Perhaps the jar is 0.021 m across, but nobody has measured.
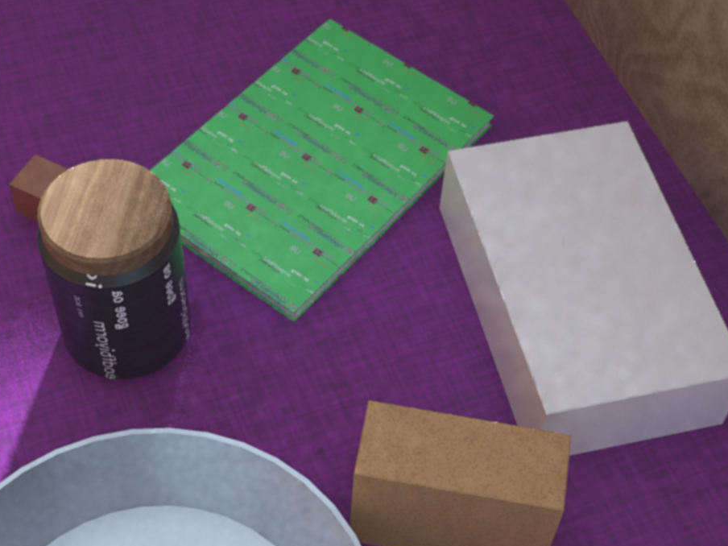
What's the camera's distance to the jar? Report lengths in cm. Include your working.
True size: about 7.5 cm
Edges: (49, 285), (182, 252)
Size in the image = sqrt((182 - 49)^2 + (285 - 252)^2) = 137 px
Focal length: about 1330 px
Distance from the camera = focal length * true size / size in the image = 1330 * 7.5 / 137 = 72.8 cm
